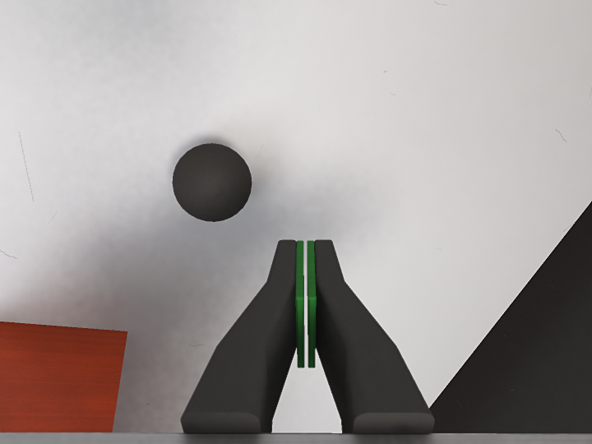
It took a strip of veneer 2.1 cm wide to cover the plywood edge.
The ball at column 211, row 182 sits 15 cm from the camera.
